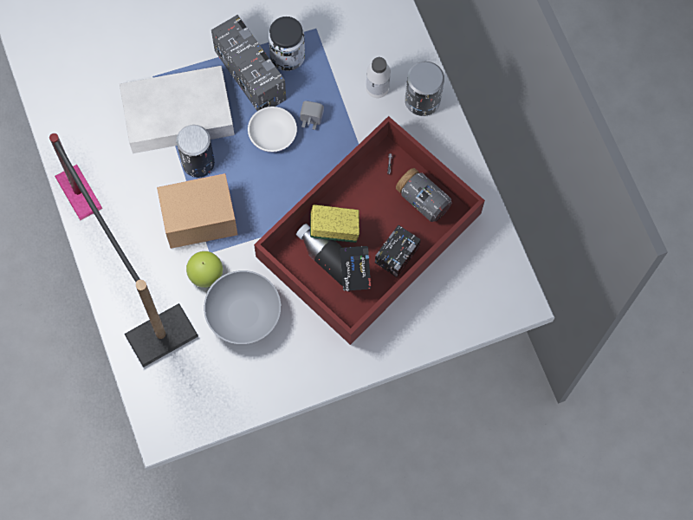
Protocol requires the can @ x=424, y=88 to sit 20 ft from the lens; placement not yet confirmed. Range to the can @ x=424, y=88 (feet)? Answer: ~9.3 ft.
